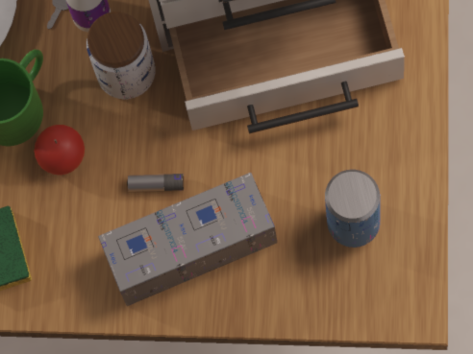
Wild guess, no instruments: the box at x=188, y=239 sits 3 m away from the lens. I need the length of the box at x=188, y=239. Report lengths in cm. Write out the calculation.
Distance ≈ 270.0 cm
Edges: (112, 271), (265, 206)
Size in the image = √((265 - 112)² + (271 - 206)²) = 166 px
Focal length ≈ 2220 px
Physical size = distance · size in the image / focal length = 270.0 · 166 / 2220 = 20.2 cm
